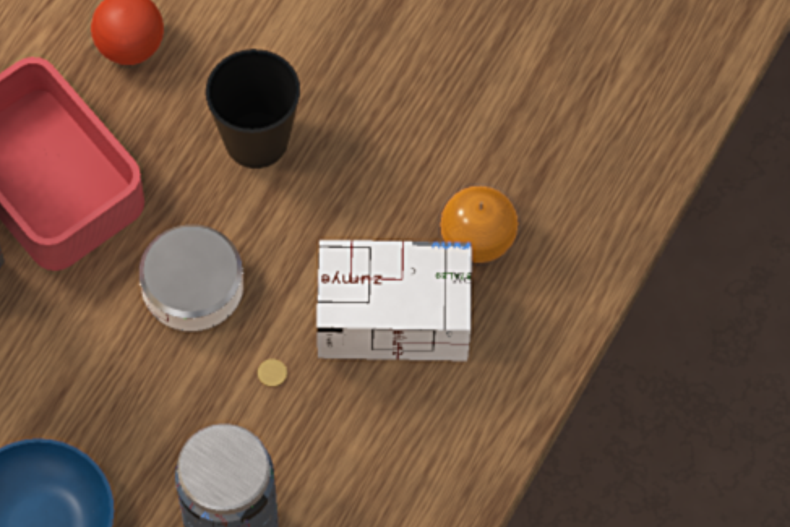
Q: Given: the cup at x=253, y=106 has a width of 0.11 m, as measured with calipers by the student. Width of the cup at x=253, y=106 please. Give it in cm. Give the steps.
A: Physical span ≈ 11.0 cm, as given
Answer: 11.0 cm
